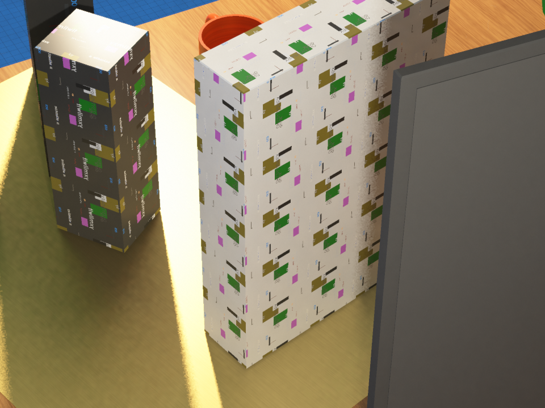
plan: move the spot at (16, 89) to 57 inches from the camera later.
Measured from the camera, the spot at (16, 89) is 57.5 inches away.
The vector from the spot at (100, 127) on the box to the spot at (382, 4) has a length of 10.8 inches.
